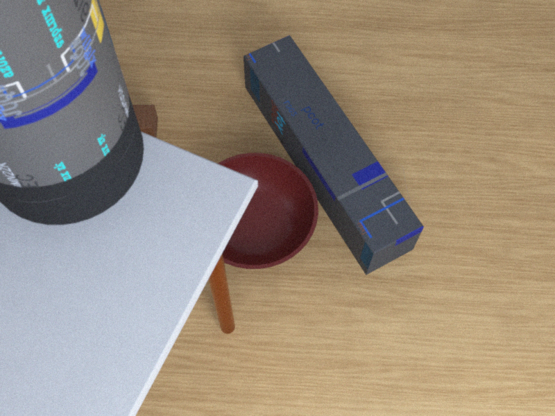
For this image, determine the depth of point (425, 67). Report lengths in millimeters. approximately 629 mm
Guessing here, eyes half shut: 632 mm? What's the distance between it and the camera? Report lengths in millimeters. approximately 629 mm
